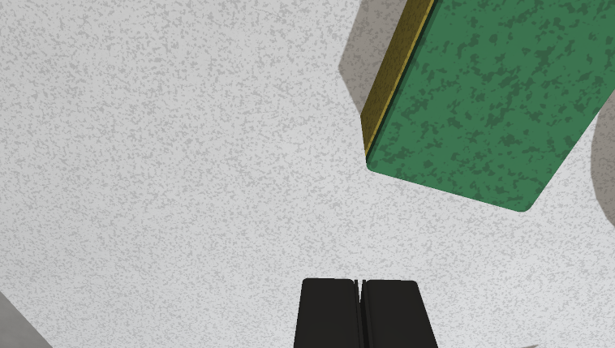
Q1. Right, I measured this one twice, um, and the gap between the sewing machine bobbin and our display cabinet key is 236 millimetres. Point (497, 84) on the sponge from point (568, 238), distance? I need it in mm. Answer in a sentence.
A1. The direct distance between point (497, 84) on the sponge and point (568, 238) works out to 117 millimetres.

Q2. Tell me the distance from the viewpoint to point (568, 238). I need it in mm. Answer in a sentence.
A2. Measured from the camera, point (568, 238) is 232 millimetres away.

